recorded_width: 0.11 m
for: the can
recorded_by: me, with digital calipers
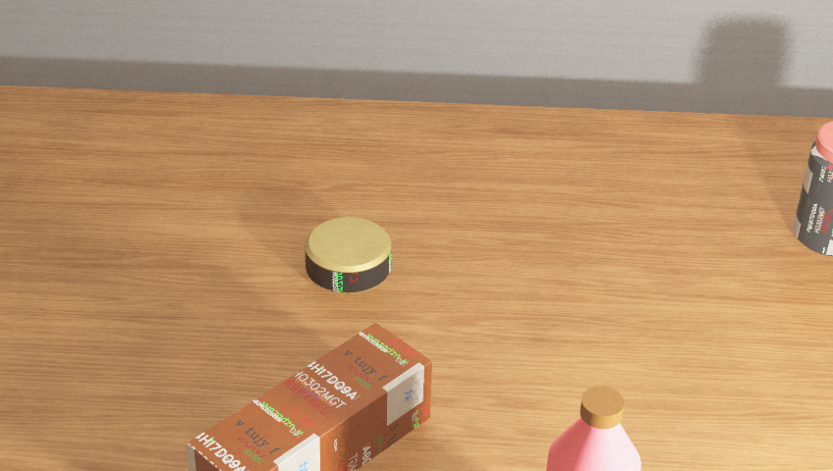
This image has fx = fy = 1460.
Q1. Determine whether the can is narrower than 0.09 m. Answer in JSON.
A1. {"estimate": false}

